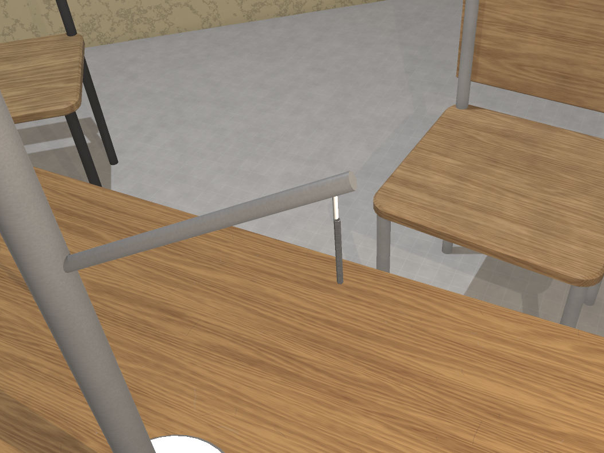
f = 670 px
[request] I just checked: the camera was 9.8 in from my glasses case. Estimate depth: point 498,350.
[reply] About 25.3 in
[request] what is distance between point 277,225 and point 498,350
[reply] About 52.5 in
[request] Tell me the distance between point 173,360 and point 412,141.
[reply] About 65.9 in
